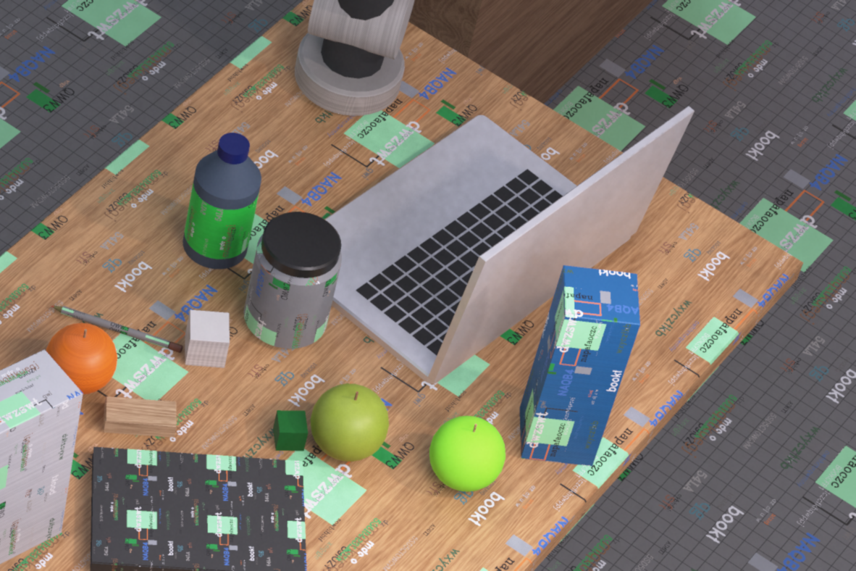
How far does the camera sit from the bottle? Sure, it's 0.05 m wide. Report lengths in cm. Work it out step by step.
True size ≈ 5.0 cm (given)
Endpoints: (191, 194), (256, 206)
Apparent size = √((256 − 191)² + (206 − 194)²) = 66 px
Focal length ≈ 3330 px
Distance from the camera = focal length × true size / apparent size = 3330 × 5.0 / 66 = 252.3 cm
